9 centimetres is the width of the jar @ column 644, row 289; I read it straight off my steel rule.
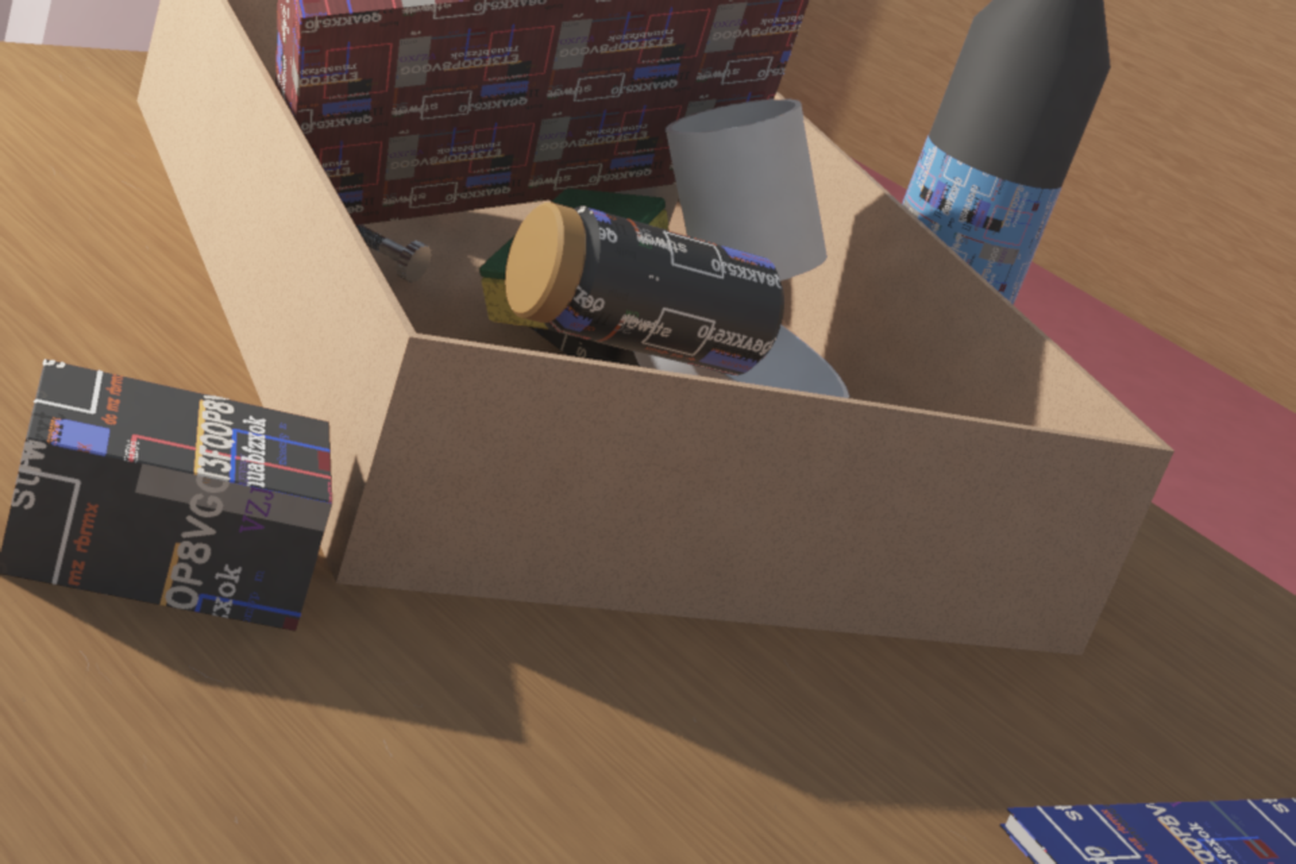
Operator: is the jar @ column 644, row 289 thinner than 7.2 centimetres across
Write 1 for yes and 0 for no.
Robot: 0
